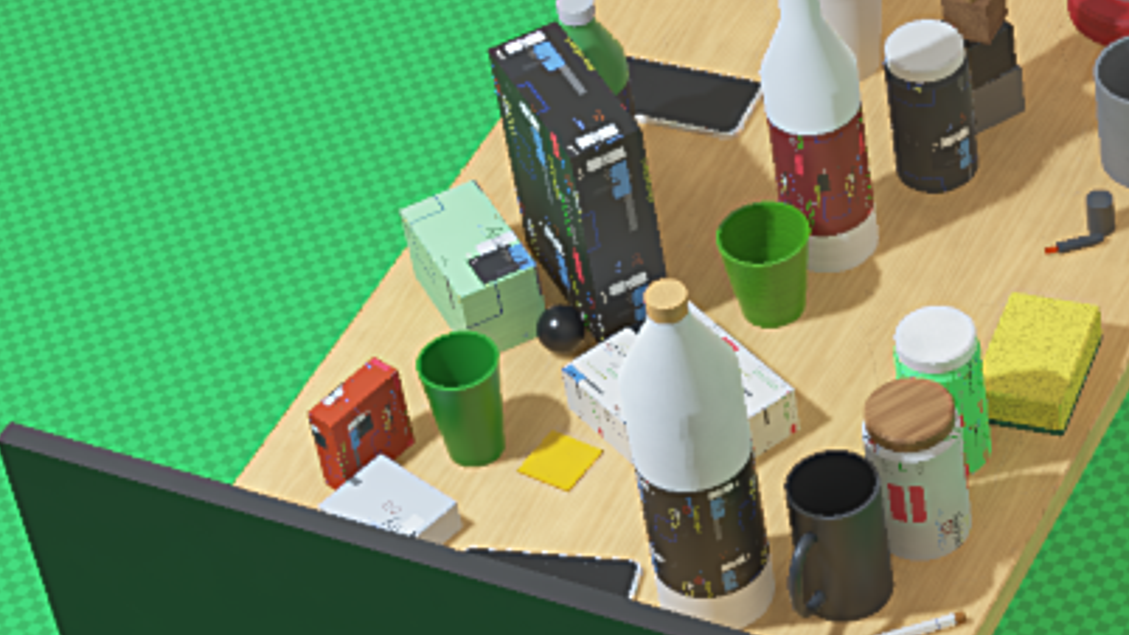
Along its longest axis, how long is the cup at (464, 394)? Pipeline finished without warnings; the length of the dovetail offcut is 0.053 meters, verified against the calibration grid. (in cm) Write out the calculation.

Depth ≈ 341.7 cm
Endpoints: (455, 332), (467, 466)
Size in pixels = sqrt((467 - 455)^2 + (466 - 332)^2) = 135 px
Focal length ≈ 4400 px
Physical size = depth * size in pixels / focal length = 341.7 * 135 / 4400 = 10.5 cm
